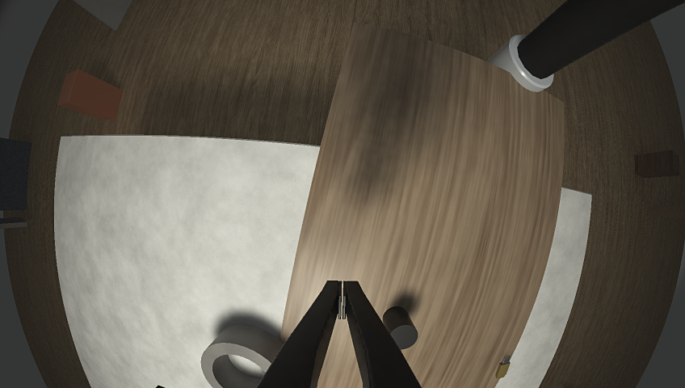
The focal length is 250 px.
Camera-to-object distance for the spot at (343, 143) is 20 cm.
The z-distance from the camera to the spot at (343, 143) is 20 cm.
